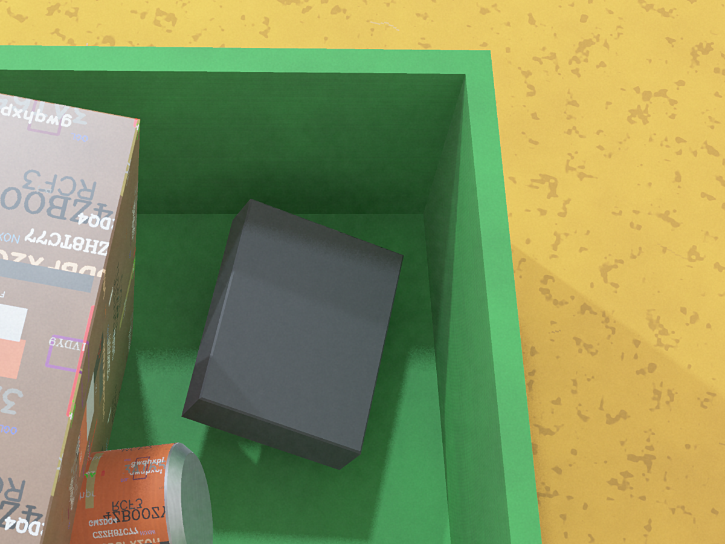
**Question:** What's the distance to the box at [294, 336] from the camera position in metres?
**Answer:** About 0.816 m.

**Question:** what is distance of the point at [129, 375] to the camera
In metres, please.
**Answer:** Looks like 0.853 m.

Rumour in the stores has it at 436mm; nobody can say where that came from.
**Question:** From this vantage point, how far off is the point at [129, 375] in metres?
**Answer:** Estimated at 0.853 m.

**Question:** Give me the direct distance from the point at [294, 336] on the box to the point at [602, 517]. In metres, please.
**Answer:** It comes to 0.153 m.

